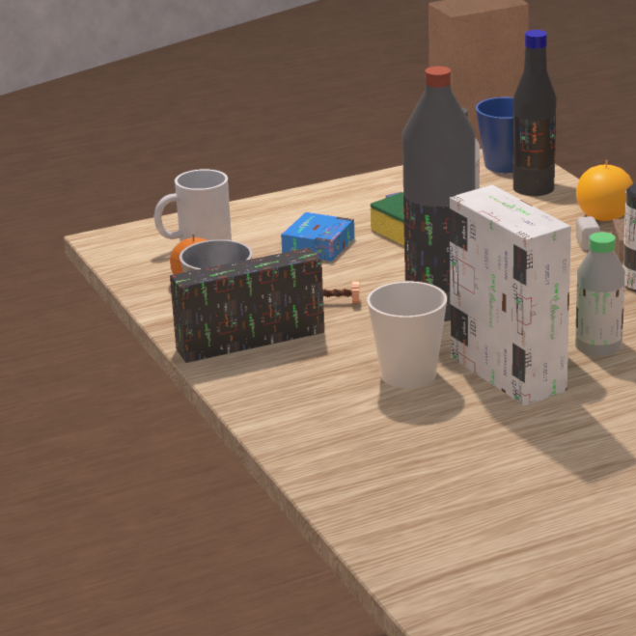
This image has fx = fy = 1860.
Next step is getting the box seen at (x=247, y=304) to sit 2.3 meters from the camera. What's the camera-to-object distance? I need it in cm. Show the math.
Real size ≈ 10.7 cm
Endpoints: (240, 262), (257, 347)
Size in pixels = √((257 - 240)² + (347 - 262)²) = 87 px
Depth = focal length · real size / size in pixels = 1860 · 10.7 / 87 = 228.8 cm
